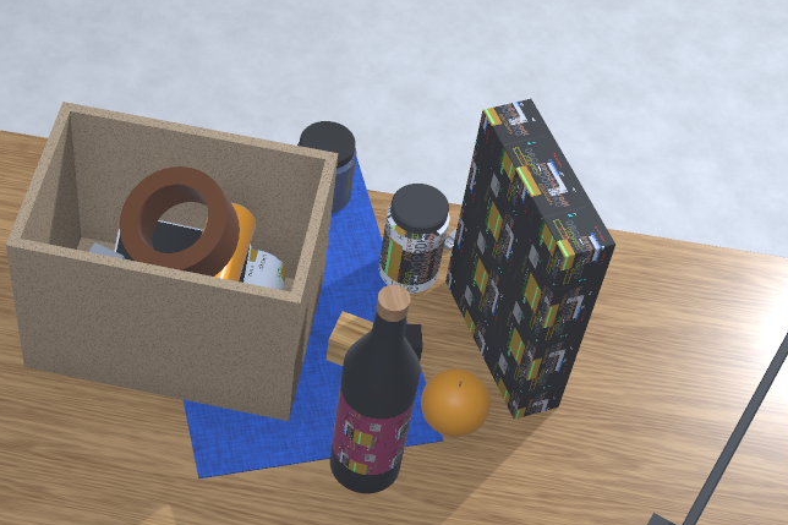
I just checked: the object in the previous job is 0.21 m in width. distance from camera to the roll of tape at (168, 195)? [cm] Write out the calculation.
Physical size ~ 12.2 cm
Edge pixels: (124, 206), (239, 229)
Size in the image = sqrt((239 - 124)**2 + (229 - 206)**2) = 117 px
Focal length ~ 1600 px
Depth = focal length * physical size / size in the image = 1600 * 12.2 / 117 = 166.8 cm
